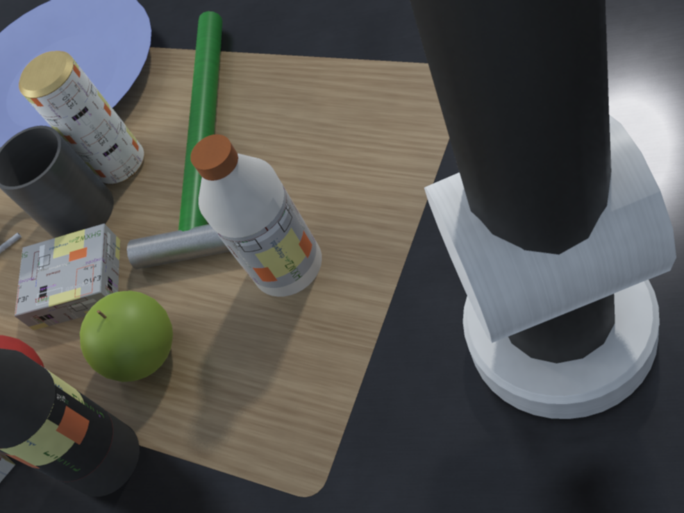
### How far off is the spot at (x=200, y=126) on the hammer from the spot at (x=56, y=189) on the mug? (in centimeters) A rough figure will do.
14 cm

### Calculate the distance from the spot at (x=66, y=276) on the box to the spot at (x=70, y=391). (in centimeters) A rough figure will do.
17 cm

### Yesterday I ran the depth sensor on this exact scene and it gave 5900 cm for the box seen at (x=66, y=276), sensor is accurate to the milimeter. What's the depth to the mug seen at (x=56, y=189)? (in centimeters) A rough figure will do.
71 cm

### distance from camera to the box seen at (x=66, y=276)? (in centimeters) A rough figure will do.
About 71 cm, going by the photo. Is 5900 cm a typo?

